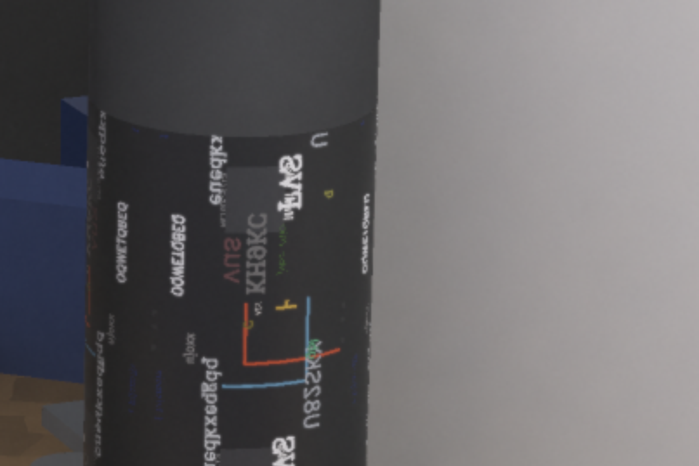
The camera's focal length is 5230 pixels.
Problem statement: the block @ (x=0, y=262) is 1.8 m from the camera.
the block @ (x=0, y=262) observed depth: 1.8 m
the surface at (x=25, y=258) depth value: 1.8 m
